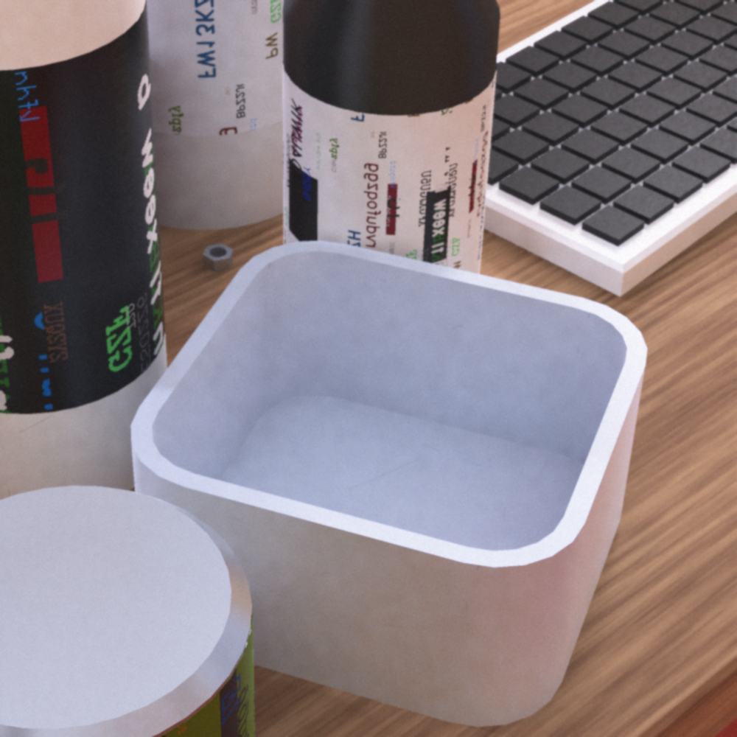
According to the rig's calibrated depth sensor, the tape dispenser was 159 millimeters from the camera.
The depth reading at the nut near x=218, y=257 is 620 millimeters.
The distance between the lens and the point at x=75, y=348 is 487 millimeters.
